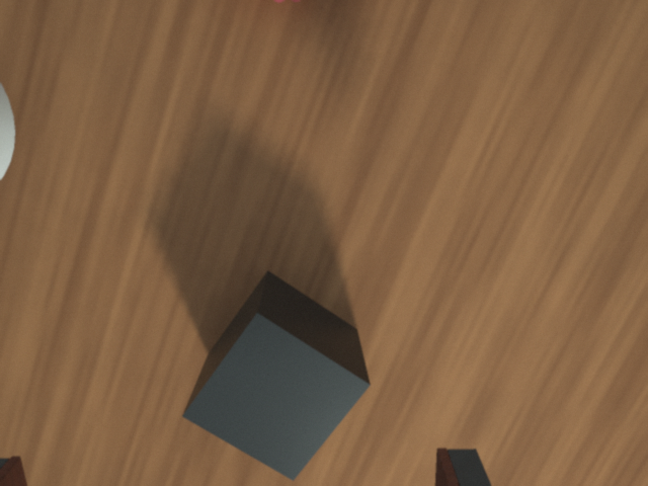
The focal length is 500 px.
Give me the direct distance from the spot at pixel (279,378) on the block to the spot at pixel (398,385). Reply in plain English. Just about 5.9 centimetres.
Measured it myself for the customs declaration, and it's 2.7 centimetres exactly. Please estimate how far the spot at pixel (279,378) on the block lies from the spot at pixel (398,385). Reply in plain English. From what you told me, 2.7 centimetres.
